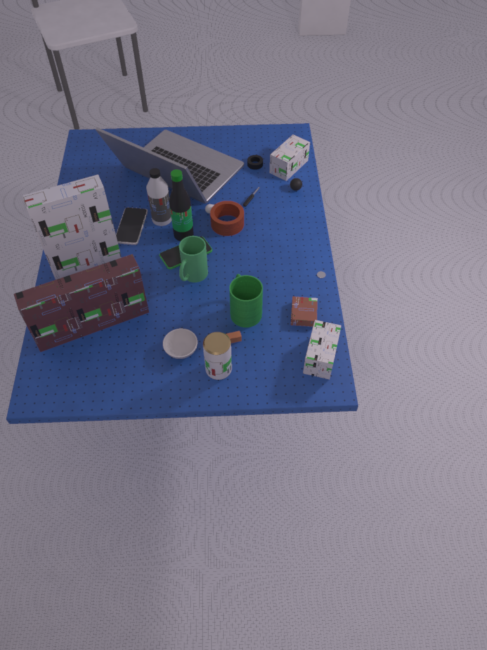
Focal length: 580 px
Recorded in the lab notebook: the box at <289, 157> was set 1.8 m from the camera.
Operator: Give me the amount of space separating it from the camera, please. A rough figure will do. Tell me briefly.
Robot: From what you told me, 1.8 m.
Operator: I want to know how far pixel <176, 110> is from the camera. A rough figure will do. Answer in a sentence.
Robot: It's 3.1 m away.
